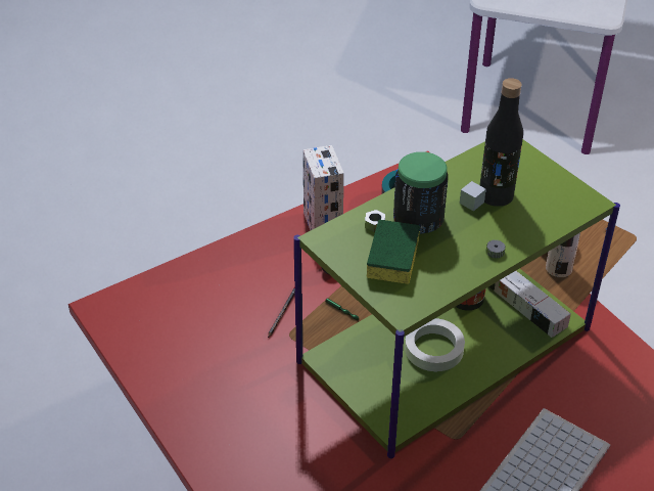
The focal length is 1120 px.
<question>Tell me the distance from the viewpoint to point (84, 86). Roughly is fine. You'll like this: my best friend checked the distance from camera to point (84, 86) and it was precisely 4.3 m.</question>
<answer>That's 4.3 m.</answer>
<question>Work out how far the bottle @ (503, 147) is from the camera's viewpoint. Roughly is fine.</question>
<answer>2.1 m from the camera.</answer>
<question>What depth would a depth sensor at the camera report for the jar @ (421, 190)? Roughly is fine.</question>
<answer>The camera is 2.1 m from the jar @ (421, 190).</answer>
